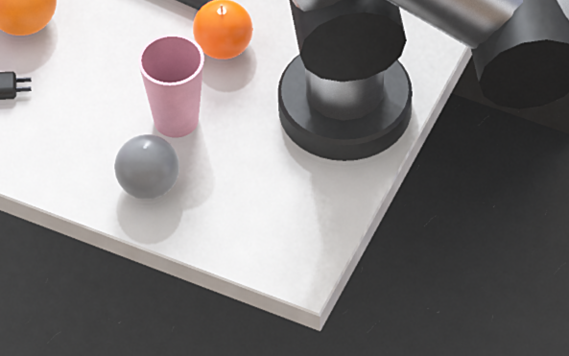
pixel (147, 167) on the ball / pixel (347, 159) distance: 0.21 metres.
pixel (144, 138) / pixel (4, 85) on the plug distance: 0.19 metres.
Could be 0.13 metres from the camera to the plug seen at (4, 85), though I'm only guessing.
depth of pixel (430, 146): 3.71 metres.
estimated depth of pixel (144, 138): 2.88 metres.
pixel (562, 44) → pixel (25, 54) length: 0.61 metres.
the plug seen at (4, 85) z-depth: 2.99 metres.
